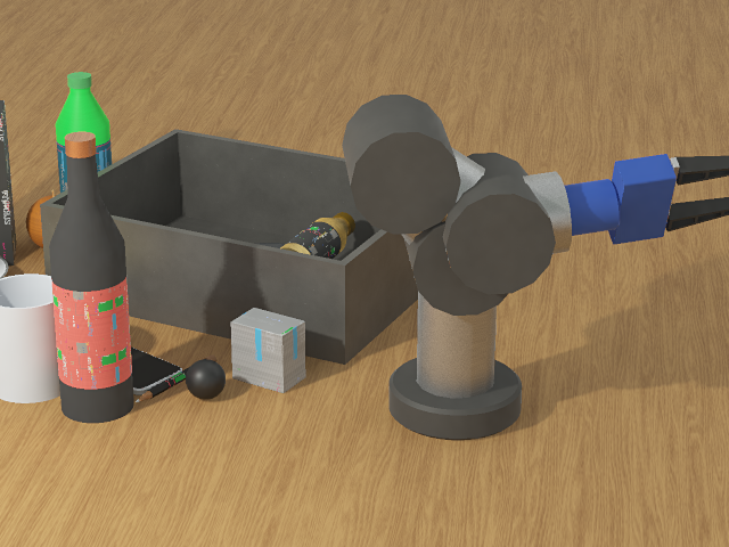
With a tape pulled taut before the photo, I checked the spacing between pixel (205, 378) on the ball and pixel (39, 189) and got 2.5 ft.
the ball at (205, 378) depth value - 6.7 ft
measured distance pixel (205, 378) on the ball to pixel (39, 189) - 2.5 ft
